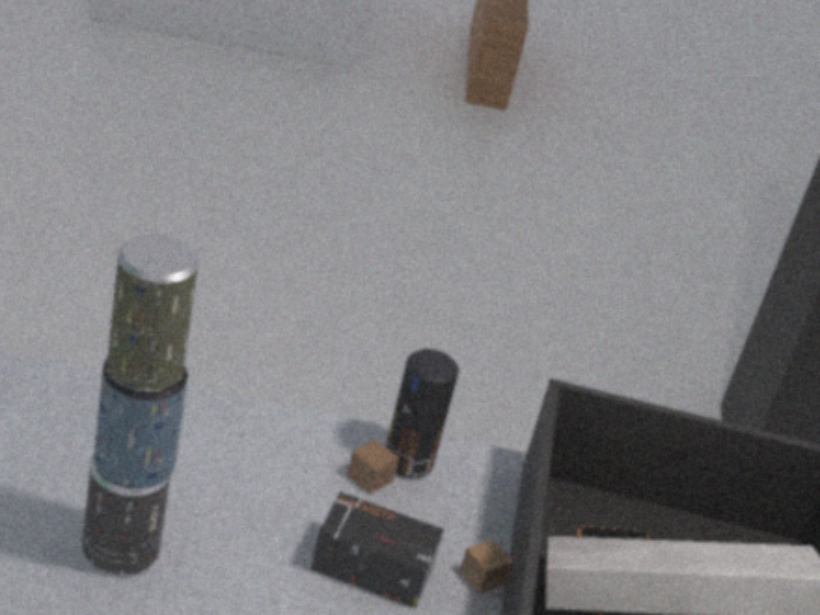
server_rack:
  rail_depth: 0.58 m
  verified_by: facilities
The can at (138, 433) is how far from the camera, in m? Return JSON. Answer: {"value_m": 1.38}
